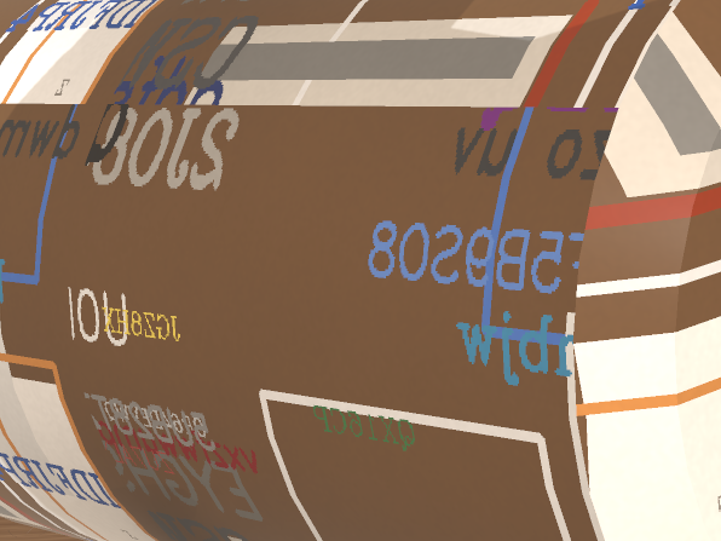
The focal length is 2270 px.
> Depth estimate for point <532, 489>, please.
Depth: 19.9 centimetres.
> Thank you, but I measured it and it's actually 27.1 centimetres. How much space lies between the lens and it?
The depth is 27.1 centimetres.
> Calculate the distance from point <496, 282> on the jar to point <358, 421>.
I get 3.3 centimetres.
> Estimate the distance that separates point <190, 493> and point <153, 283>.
It comes to 3.3 centimetres.
